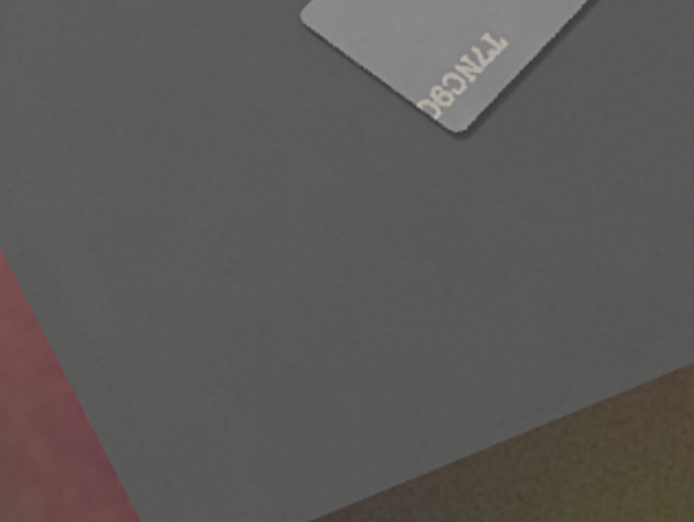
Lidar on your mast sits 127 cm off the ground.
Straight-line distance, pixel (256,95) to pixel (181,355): 8 cm.
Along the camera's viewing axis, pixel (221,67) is 95 cm out.
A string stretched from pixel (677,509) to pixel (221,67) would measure 18 cm.
